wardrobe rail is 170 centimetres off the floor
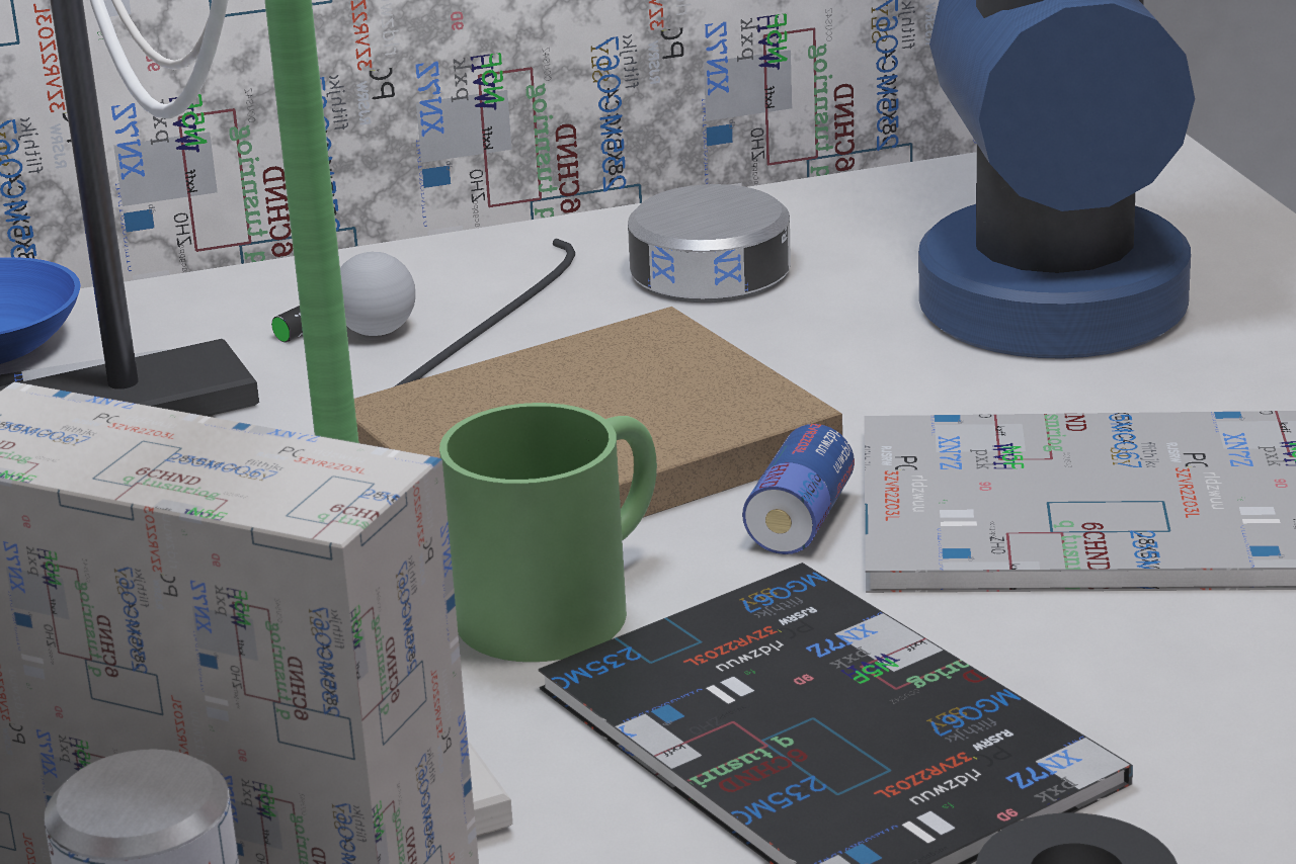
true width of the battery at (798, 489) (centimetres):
3
